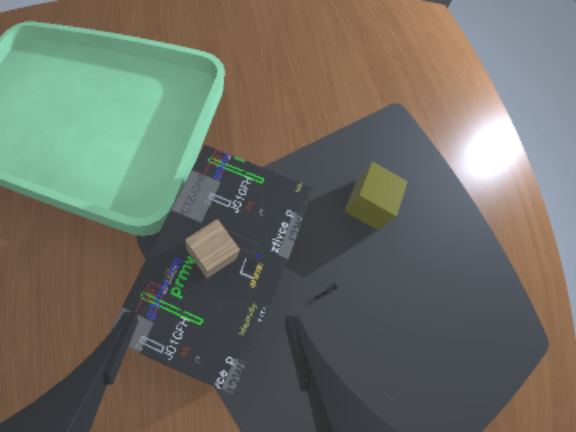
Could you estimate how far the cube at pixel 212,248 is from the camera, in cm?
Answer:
19.2 centimeters
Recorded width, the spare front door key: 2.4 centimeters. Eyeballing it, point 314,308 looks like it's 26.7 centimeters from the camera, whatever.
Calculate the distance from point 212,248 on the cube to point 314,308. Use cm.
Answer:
11.7 centimeters
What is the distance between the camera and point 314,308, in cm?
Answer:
27.7 centimeters
